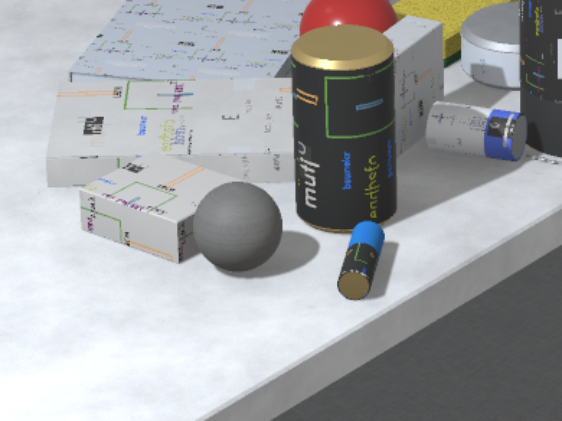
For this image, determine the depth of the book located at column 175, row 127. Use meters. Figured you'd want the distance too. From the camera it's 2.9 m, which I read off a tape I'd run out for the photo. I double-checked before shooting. The scene depth at the book located at column 175, row 127 is 2.9 meters.
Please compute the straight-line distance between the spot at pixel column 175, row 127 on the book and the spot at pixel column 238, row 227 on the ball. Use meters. Between the spot at pixel column 175, row 127 on the book and the spot at pixel column 238, row 227 on the ball, the distance is 0.23 meters.
